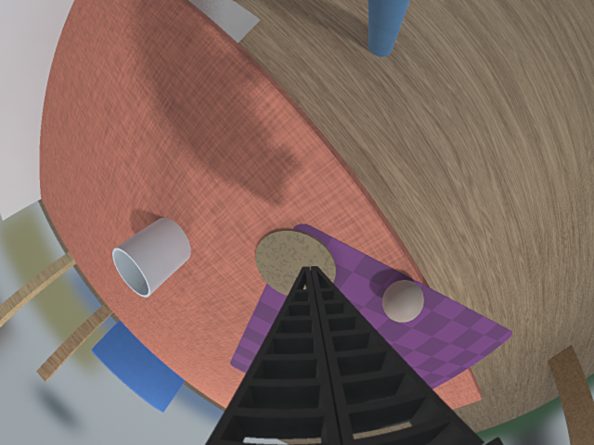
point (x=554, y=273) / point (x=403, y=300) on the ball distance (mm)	1539
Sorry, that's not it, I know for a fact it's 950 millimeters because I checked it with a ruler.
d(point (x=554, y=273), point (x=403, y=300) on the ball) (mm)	950
